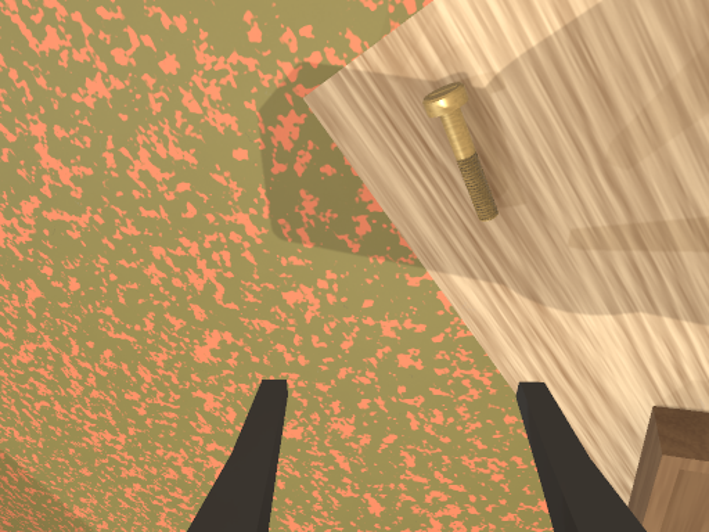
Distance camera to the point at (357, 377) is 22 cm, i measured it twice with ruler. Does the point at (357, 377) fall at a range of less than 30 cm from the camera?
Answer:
yes
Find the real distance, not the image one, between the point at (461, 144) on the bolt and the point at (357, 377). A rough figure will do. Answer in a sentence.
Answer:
A string stretched from the point at (461, 144) on the bolt to the point at (357, 377) would measure 11 cm.
